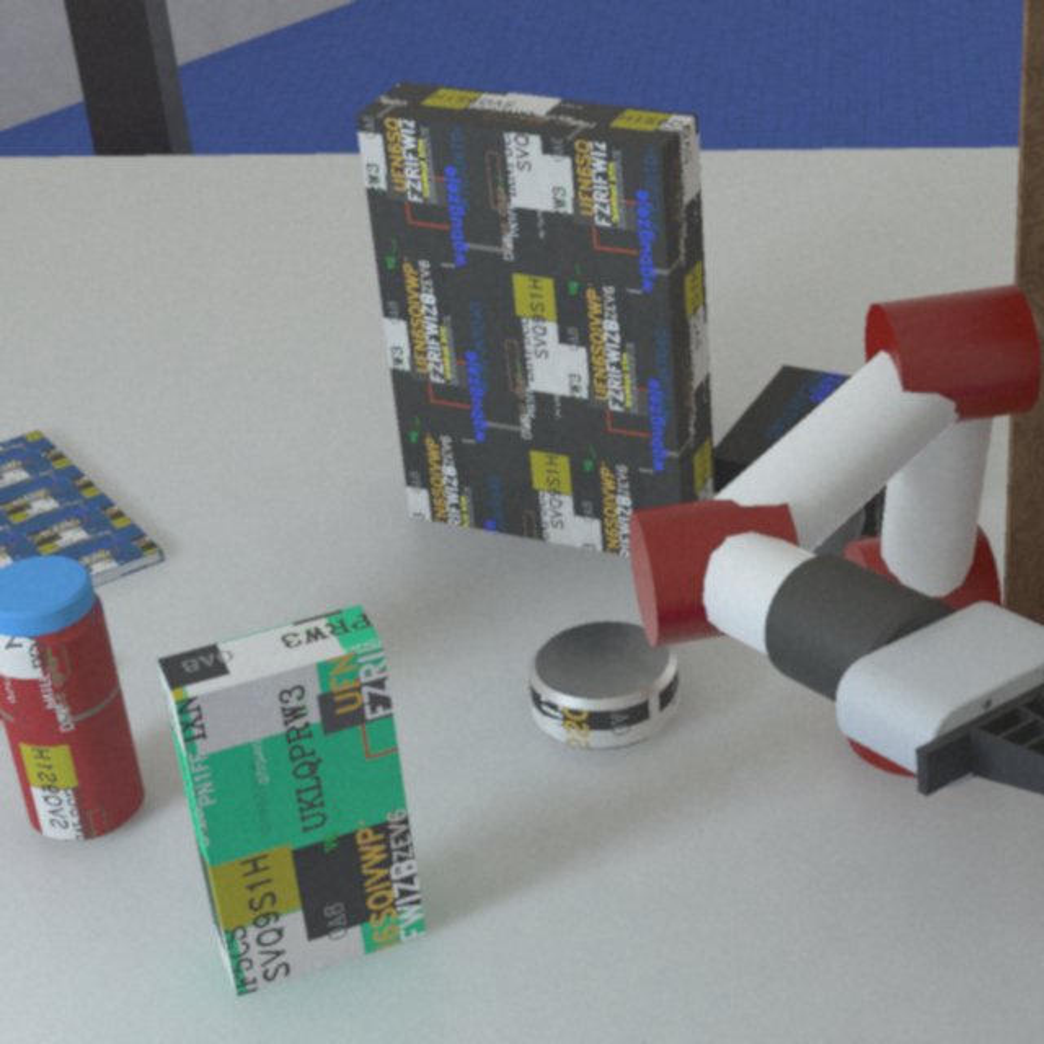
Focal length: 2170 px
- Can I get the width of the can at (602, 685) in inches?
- Roughly 3.2 in.
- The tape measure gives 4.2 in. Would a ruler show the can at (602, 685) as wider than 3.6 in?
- yes
